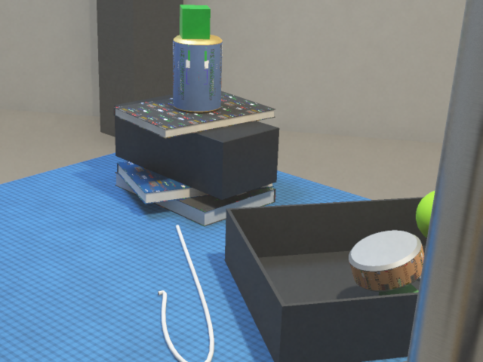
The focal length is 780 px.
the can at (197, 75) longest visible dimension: 0.111 m.
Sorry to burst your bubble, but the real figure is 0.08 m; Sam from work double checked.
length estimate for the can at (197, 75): 0.08 m.
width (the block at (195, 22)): 0.032 m.
